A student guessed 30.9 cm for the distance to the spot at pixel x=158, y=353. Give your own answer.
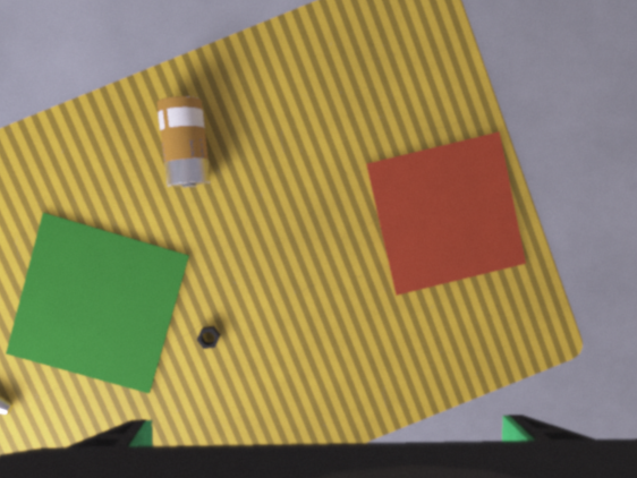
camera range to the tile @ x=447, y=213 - 31 cm
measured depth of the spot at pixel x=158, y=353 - 30.4 cm
